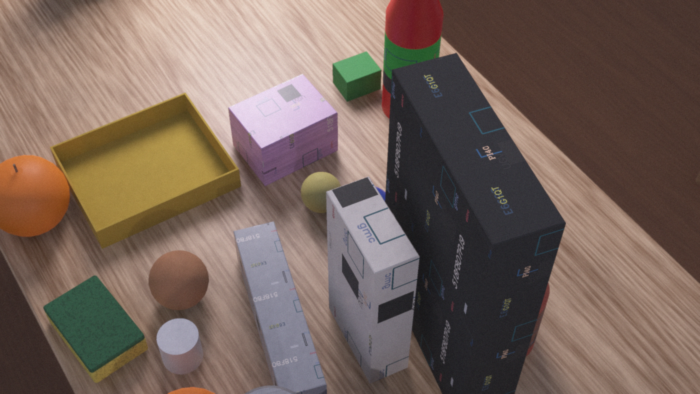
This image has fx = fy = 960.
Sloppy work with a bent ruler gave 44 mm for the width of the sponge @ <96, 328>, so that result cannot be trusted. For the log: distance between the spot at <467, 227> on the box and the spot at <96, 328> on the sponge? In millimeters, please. 392
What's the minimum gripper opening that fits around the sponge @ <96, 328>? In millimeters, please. 59
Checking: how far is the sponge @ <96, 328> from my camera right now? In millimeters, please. 885
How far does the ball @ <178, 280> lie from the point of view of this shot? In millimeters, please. 888
